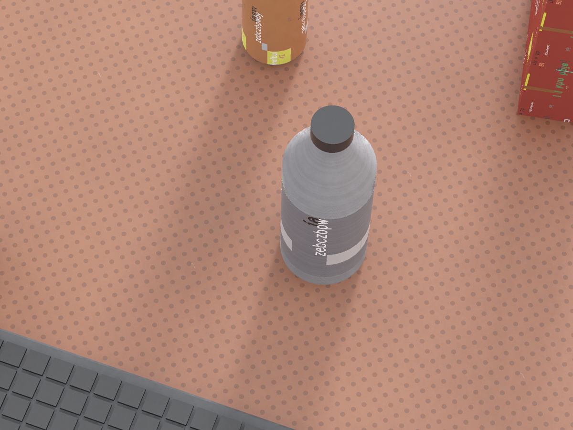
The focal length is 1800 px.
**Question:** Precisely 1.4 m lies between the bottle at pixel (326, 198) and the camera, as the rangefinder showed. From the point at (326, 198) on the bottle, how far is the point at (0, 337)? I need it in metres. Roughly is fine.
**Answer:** It comes to 0.3 m.

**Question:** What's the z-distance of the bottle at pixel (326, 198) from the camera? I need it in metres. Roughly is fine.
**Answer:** It's 1.4 m, as stated.

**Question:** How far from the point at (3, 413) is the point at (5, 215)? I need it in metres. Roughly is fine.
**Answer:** 0.2 m

